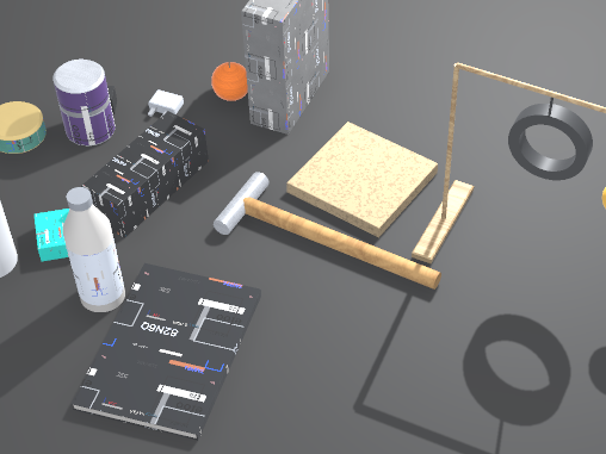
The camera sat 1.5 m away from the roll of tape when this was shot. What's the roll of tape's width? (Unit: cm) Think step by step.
Distance ≈ 150.0 cm, as given
Edge pixels: (515, 124), (586, 159)
Apparent size = sqrt((586 - 515)^2 + (159 - 124)^2) = 79 px
Focal length ≈ 1250 px
True size = distance * apparent size / focal length = 150.0 * 79 / 1250 = 9.5 cm
